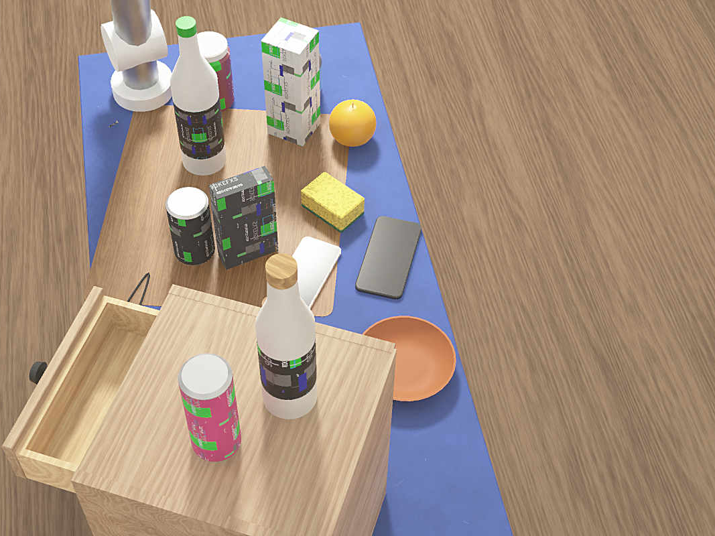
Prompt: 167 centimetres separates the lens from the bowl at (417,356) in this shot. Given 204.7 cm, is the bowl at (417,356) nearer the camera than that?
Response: Yes

